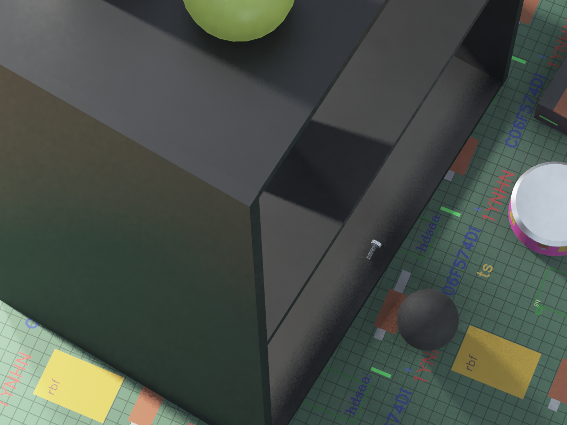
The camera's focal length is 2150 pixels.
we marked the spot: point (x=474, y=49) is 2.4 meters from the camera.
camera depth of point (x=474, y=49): 2.4 meters.
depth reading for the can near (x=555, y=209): 2.3 meters.
